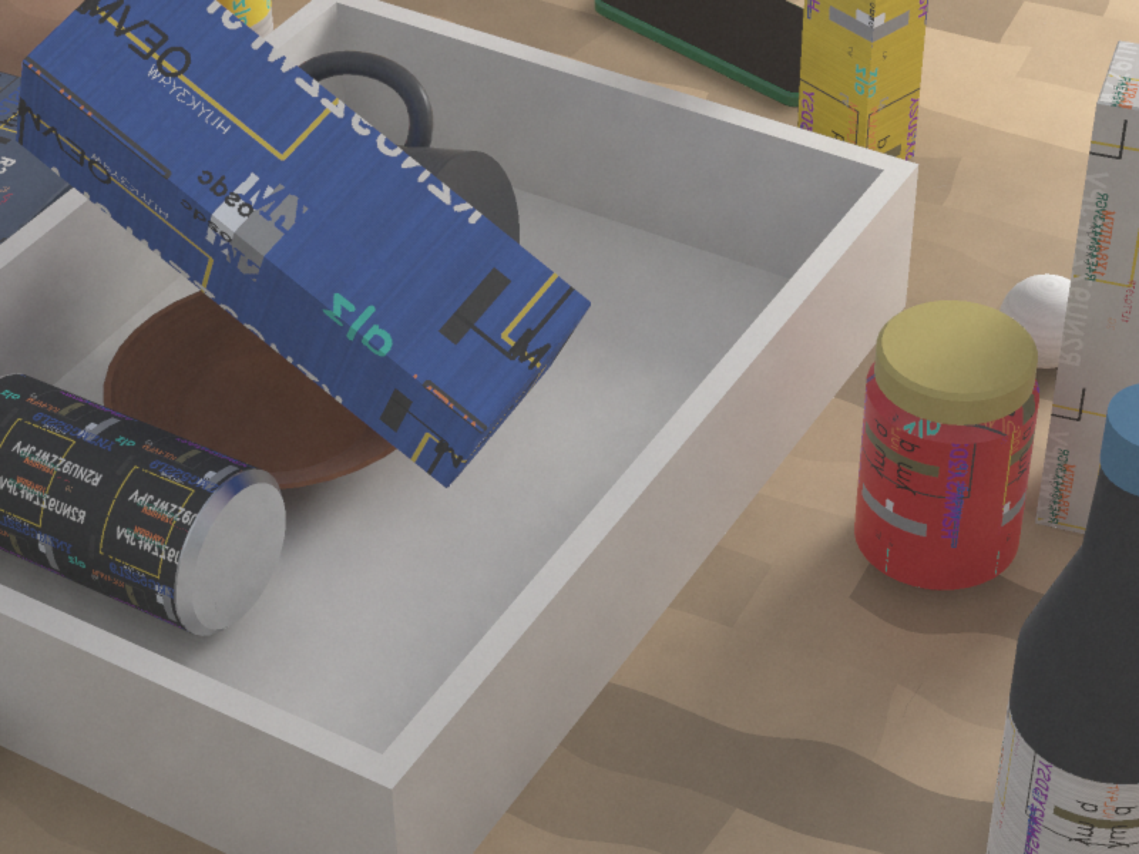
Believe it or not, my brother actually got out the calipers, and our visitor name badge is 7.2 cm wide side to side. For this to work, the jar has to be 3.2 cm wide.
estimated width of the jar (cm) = 6.3
